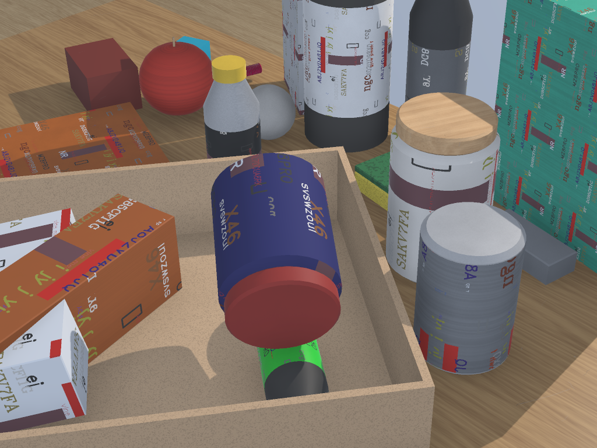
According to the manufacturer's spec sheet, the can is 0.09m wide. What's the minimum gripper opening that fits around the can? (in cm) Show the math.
Actual size ~ 9.0 cm (from the question)
There's nothing to calculate: the width is 9.0 cm.
